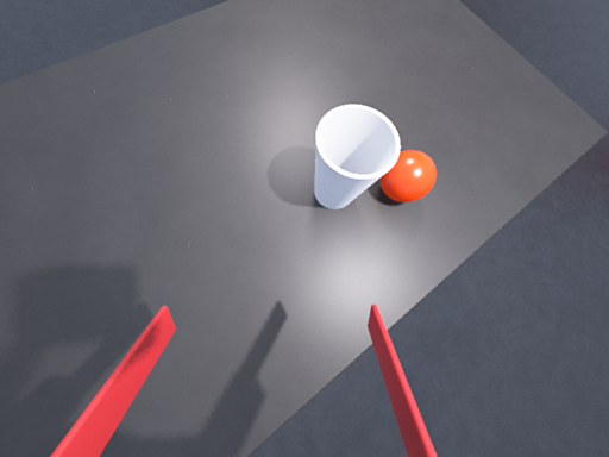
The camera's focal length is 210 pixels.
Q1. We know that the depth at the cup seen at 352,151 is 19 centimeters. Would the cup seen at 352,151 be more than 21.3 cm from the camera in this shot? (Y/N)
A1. N

